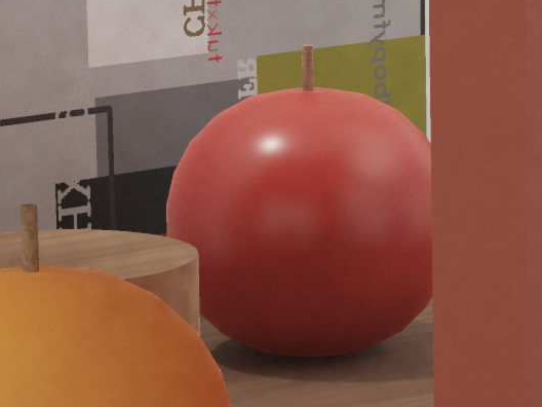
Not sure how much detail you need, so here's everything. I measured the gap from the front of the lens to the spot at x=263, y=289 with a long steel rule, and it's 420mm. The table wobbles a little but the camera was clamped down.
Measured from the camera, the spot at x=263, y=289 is 420mm away.
